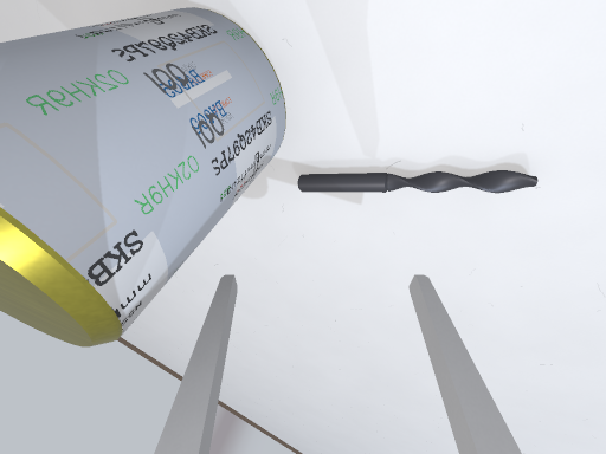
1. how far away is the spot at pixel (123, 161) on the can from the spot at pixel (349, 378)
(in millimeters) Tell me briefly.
Straight line: 320 millimetres.
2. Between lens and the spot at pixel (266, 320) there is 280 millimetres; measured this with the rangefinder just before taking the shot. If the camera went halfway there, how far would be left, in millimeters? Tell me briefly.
Going by the figure you gave, it's 140 millimetres.
